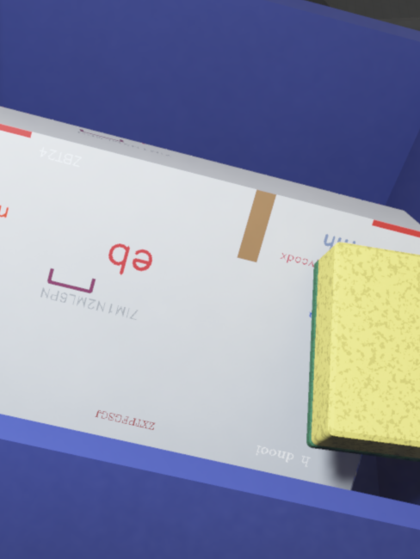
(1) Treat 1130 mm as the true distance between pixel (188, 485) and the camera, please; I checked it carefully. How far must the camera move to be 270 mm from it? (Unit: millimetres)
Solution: 860 mm
